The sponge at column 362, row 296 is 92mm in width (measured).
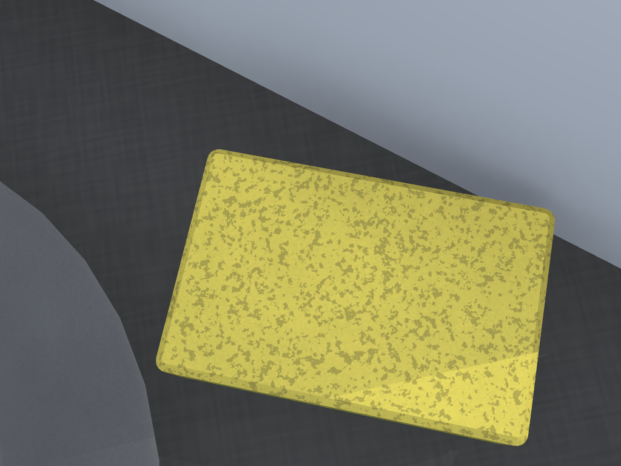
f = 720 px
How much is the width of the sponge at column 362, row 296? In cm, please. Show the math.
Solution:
True size = 9.2 cm (given)
No estimate is needed, so the answer is 9.2 cm.
